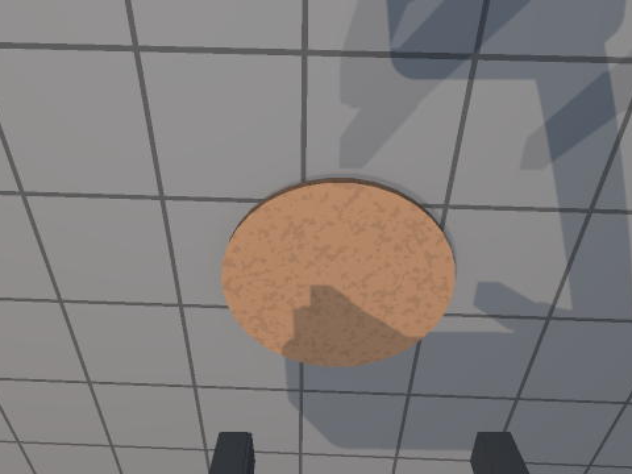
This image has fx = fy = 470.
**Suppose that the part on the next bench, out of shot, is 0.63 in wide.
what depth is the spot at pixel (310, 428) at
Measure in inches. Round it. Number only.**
9

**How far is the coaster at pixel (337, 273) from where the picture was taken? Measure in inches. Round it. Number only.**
7

